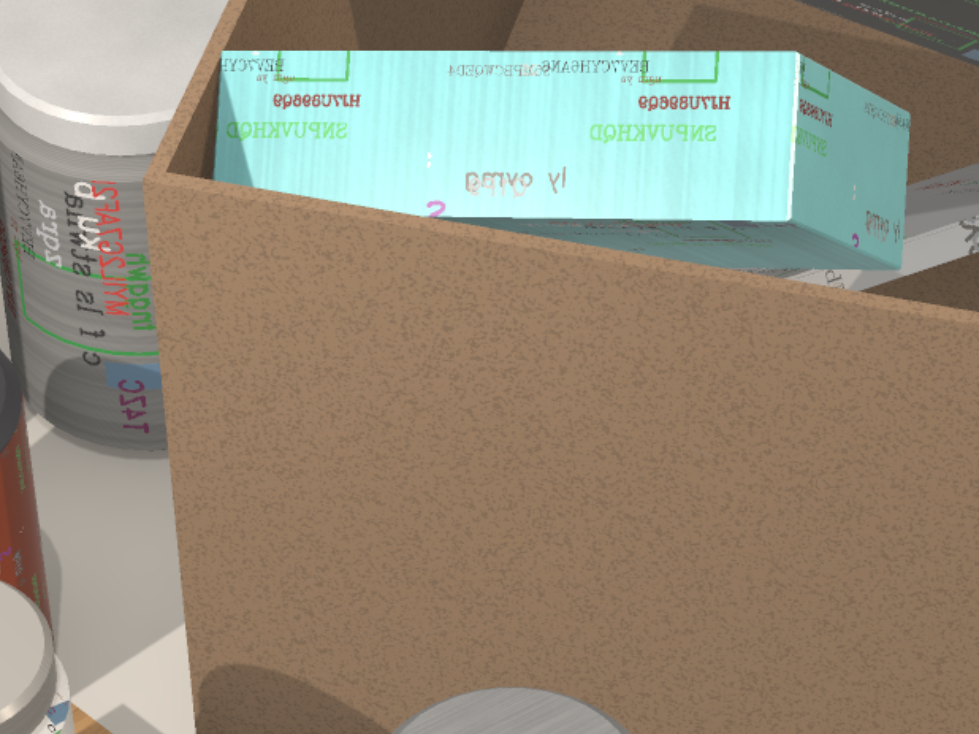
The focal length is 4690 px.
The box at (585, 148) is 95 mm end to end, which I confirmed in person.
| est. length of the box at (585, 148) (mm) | 95 |
